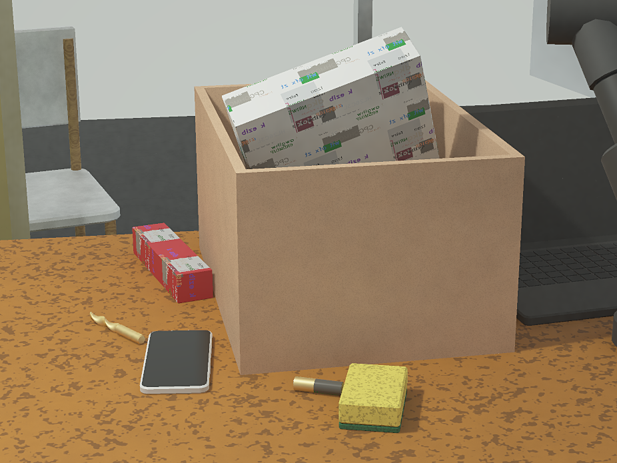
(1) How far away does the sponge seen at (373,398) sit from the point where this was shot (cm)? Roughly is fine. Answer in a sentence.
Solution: The camera sees the sponge seen at (373,398) at a depth of 122 cm.
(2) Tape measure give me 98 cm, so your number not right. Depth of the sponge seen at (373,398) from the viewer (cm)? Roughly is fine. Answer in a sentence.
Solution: The depth of the sponge seen at (373,398) is 98 cm.
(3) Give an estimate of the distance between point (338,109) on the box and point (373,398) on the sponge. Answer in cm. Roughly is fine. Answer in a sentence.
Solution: The direct distance between point (338,109) on the box and point (373,398) on the sponge works out to 26 cm.
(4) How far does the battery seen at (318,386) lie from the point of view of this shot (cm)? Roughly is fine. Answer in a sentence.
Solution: The distance from the camera to the battery seen at (318,386) is 103 cm.
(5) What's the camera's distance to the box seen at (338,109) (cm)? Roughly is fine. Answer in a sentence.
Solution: The z-distance from the camera to the box seen at (338,109) is 110 cm.
